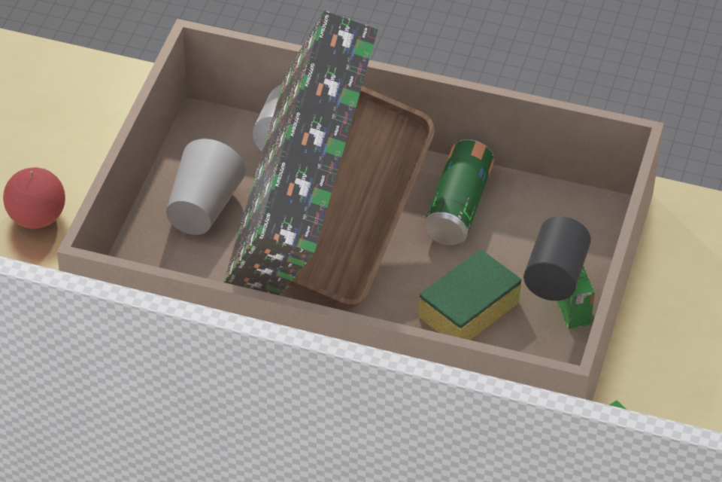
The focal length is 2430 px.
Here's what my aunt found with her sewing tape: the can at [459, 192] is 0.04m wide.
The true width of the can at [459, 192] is 0.04m.
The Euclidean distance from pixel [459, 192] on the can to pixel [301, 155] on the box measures 0.26m.
